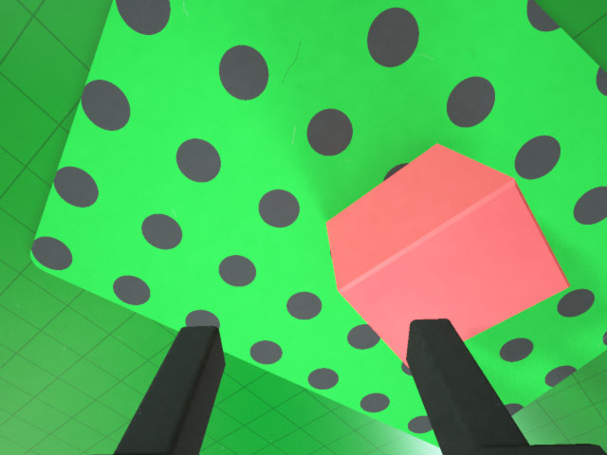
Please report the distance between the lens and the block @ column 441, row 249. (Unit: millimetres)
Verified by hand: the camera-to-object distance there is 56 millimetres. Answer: 56 millimetres.
